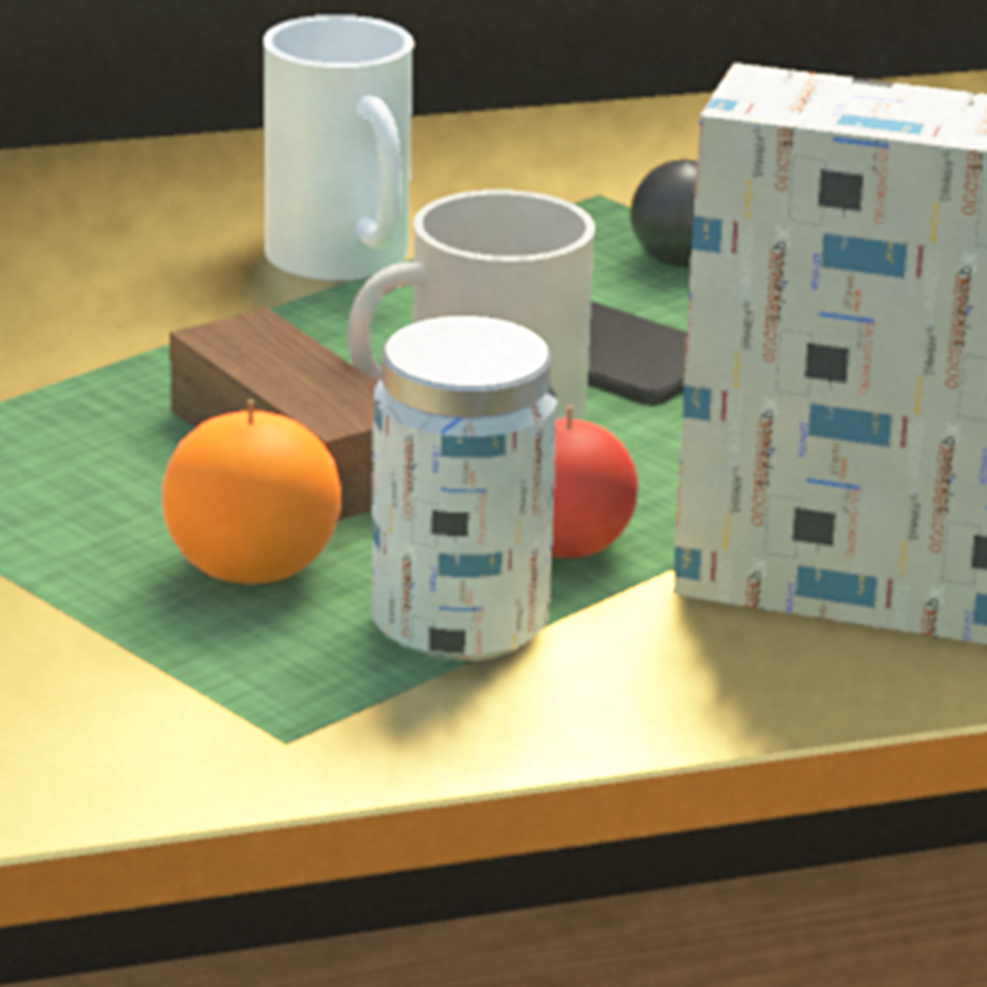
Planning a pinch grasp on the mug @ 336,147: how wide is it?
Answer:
My estimate is 0.07 m.
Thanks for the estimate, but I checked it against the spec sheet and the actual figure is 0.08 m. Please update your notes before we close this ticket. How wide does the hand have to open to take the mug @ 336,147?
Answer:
0.08 m wide.
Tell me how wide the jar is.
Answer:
0.08 m wide.
